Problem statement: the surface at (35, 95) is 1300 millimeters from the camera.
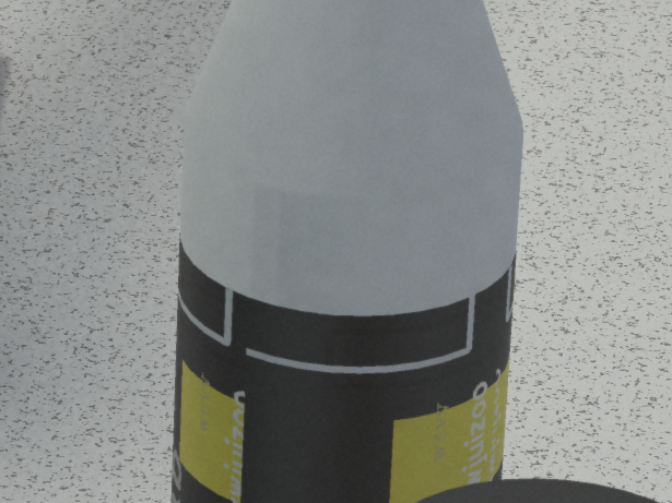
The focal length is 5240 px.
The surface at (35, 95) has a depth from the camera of 1300 millimeters.
